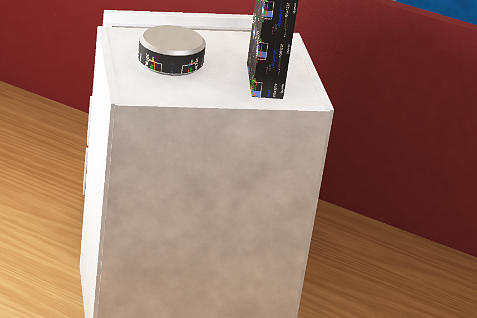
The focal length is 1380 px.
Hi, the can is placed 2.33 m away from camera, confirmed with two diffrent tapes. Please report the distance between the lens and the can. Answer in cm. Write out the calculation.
Distance from the camera = 233.0 cm, as given
No estimate is needed, so the answer is 233.0 cm.
